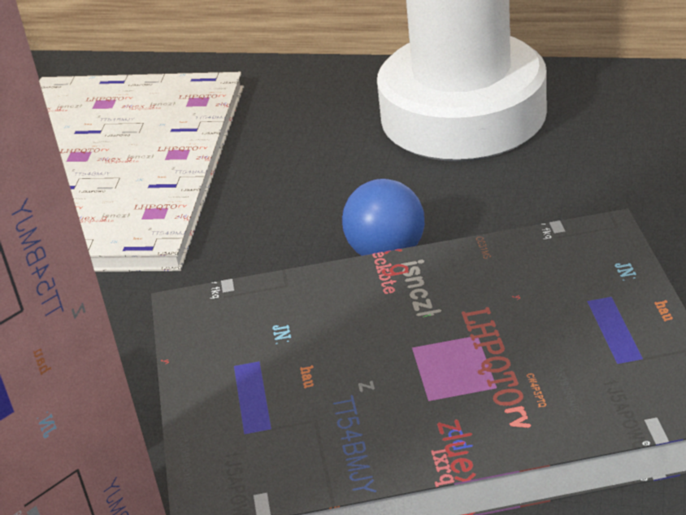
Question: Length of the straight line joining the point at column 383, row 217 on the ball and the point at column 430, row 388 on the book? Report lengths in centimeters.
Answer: 12 cm

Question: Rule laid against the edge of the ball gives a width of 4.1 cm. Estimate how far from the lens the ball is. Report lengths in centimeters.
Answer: 67.5 cm

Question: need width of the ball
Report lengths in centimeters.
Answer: 4.1 cm

